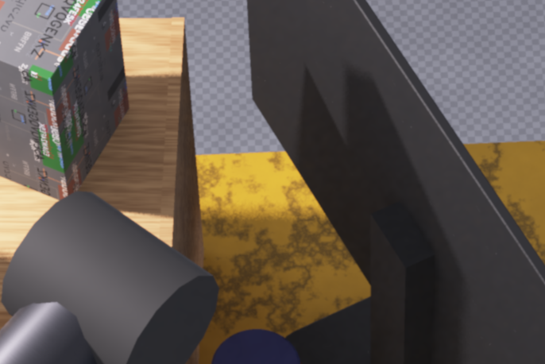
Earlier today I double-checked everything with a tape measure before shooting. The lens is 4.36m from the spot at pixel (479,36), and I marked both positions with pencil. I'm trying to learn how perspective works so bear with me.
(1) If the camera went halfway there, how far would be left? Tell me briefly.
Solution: That would be 2.18m.
